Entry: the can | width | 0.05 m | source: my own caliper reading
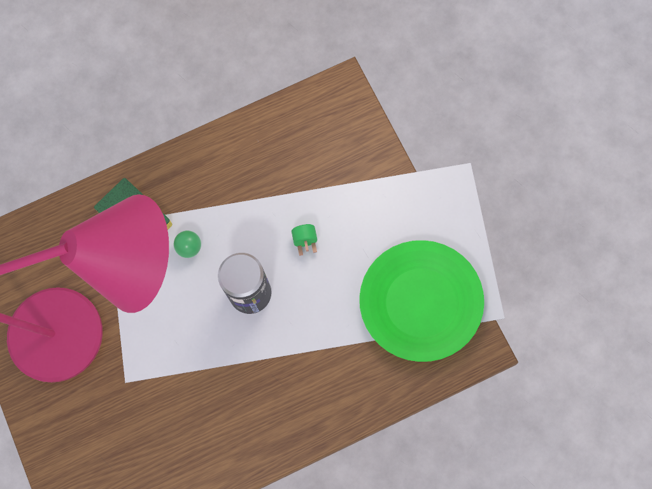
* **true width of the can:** 0.05 m.
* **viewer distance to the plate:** 1.17 m.
